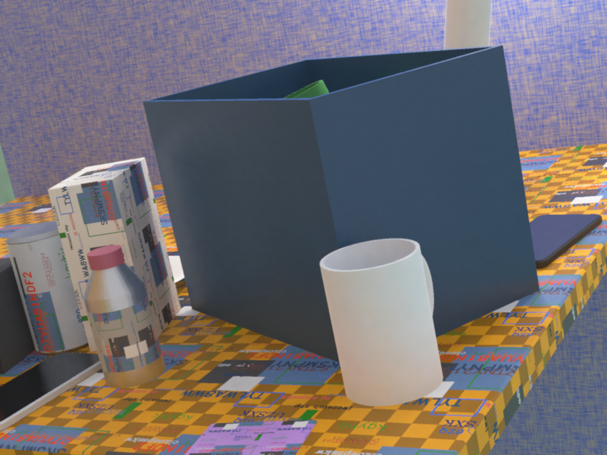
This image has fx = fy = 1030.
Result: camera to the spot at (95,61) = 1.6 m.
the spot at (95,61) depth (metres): 1.6
